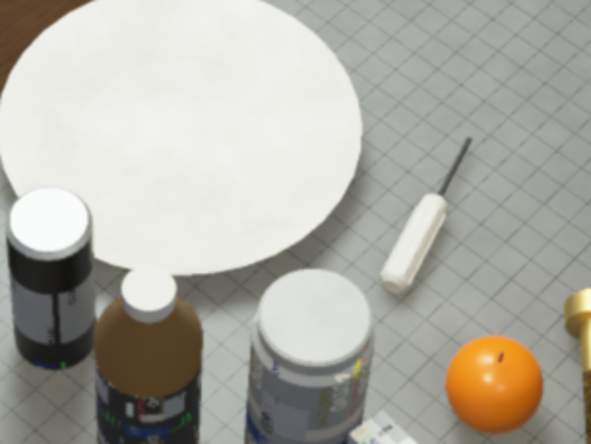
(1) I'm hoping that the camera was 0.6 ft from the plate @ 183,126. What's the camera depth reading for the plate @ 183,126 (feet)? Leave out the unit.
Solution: 5.1
